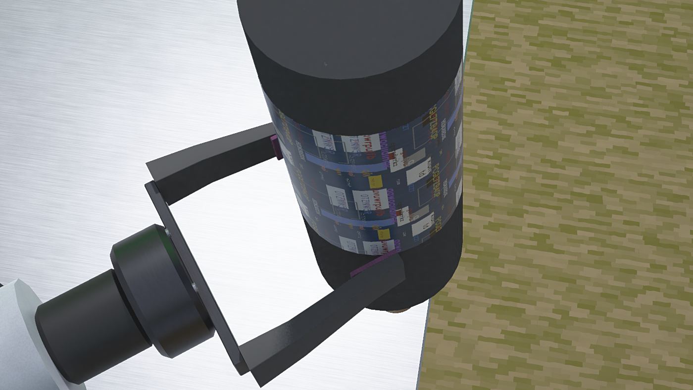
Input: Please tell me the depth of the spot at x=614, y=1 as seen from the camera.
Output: About 2124 mm
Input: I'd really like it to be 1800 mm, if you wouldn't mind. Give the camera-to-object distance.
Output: About 2124 mm
